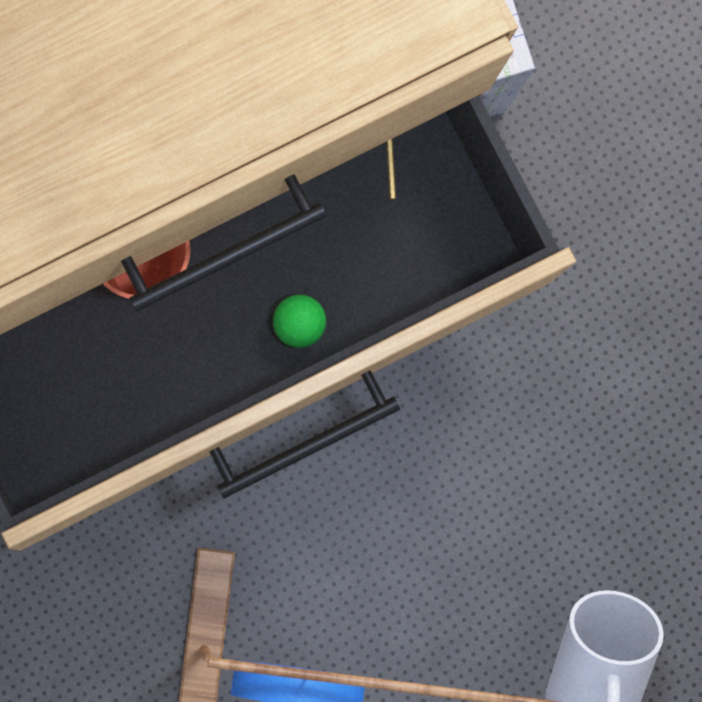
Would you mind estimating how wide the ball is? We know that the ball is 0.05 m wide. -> 0.05 m
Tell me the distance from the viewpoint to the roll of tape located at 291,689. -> 2.24 m
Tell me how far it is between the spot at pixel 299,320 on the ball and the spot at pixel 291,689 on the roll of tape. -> 0.37 m
